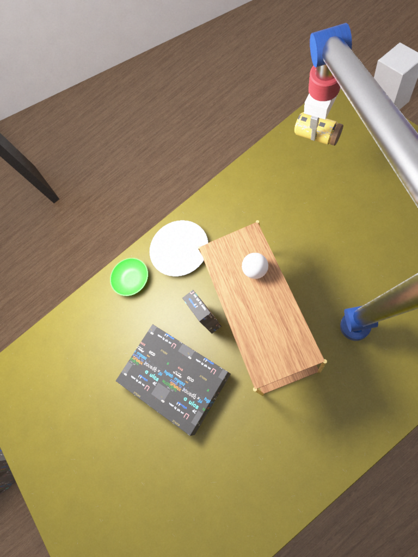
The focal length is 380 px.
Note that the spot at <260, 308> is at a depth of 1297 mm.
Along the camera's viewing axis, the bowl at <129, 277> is 1798 mm out.
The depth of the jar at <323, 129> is 1363 mm.
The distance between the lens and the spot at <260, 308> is 1297 mm.
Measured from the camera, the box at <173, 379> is 1517 mm away.
